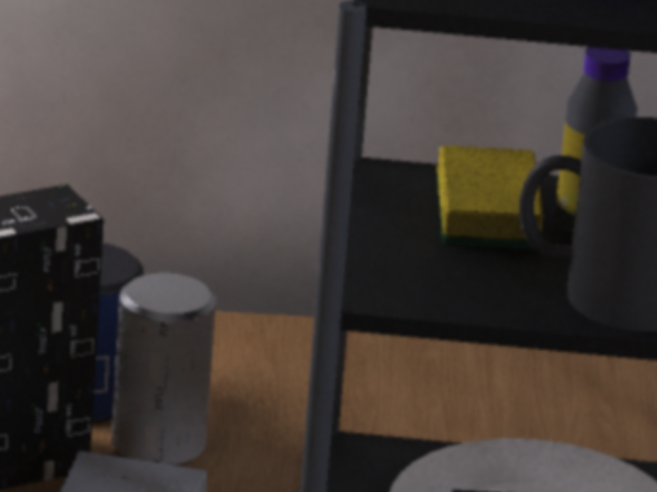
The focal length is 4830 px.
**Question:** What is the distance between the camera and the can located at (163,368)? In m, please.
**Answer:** 3.3m

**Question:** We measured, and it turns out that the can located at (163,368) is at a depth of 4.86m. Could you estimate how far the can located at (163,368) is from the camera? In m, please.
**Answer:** 4.86m

